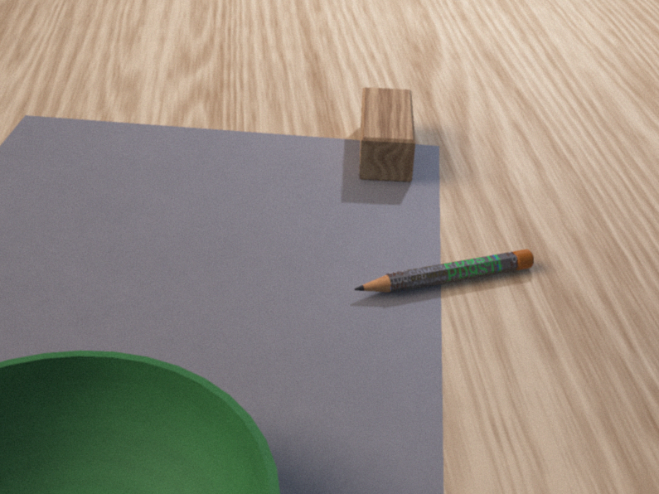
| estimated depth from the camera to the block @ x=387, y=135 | 49.4 cm |
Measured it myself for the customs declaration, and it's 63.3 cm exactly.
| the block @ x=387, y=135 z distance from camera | 63.3 cm |
